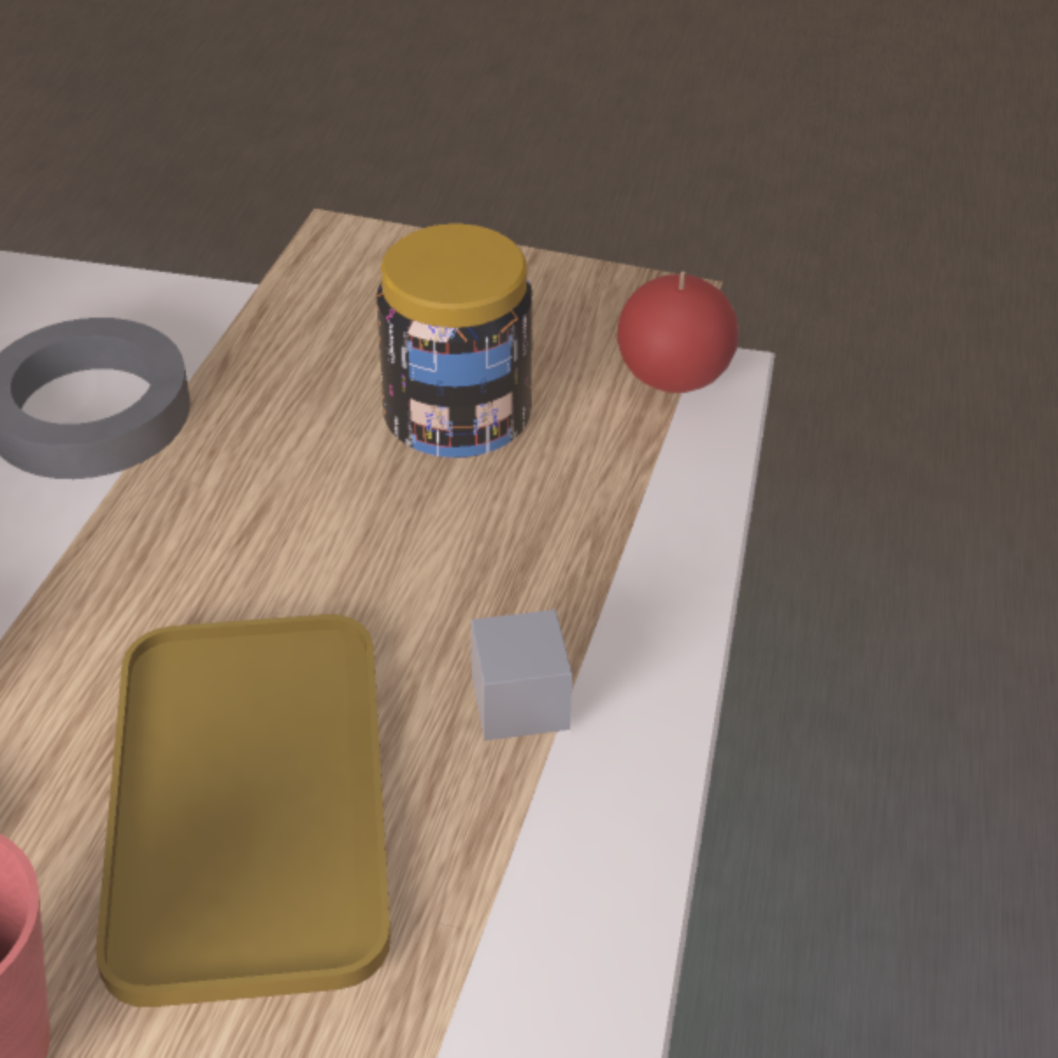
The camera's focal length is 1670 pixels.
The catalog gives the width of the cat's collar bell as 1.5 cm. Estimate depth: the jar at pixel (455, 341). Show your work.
True size ≈ 7.7 cm
Edge pixels: (379, 341), (530, 341)
Size in the image = 530 − 379 = 151 px
Distance from the camera = focal length × true size / size in the image = 1670 × 7.7 / 151 = 85.2 cm
